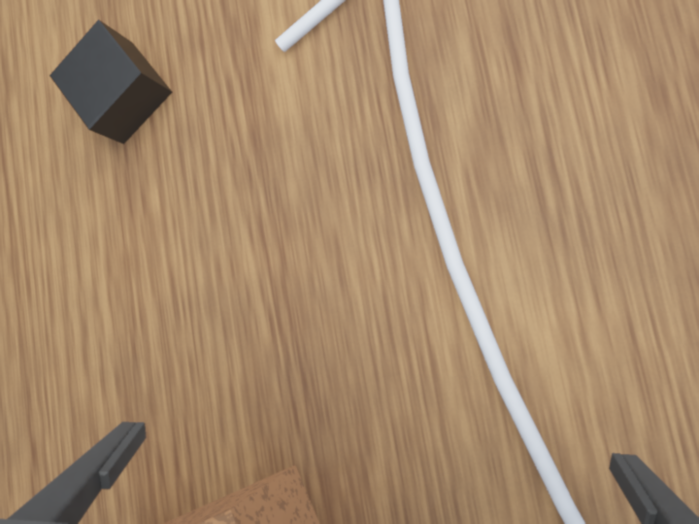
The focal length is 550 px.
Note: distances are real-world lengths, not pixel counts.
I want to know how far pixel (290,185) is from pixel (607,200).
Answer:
That's roughly 11.3 cm.
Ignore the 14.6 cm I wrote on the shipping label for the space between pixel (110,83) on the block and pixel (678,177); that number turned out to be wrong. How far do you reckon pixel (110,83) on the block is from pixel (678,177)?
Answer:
Somewhere around 20.7 cm.
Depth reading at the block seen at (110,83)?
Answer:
It's about 21.7 cm away.
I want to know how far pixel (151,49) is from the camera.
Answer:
It's about 23.9 cm away.
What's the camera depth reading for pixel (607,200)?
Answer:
That's 18 cm.
